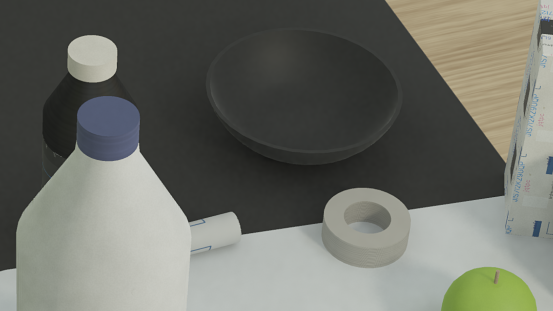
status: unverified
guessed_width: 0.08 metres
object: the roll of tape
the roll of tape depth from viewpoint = 1.38 metres
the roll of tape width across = 0.06 metres
